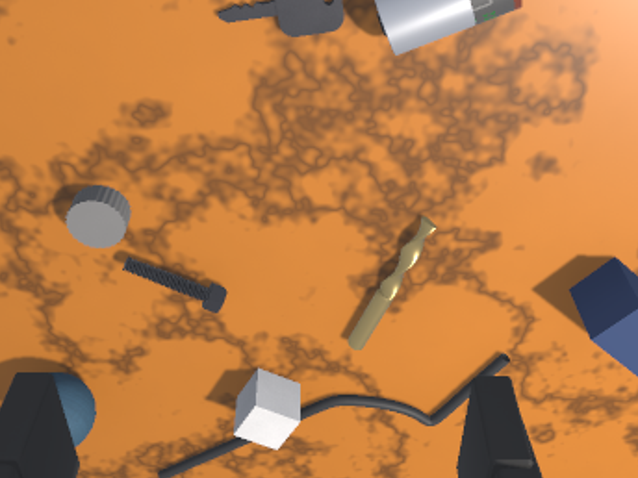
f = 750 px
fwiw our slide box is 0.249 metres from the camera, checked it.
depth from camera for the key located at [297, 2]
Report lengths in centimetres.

~29 cm.

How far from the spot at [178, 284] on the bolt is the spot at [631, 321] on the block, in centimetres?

~21.4 cm.

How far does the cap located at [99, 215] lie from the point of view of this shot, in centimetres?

~33.8 cm.

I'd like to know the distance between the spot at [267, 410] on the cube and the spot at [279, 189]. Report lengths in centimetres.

~12.4 cm.

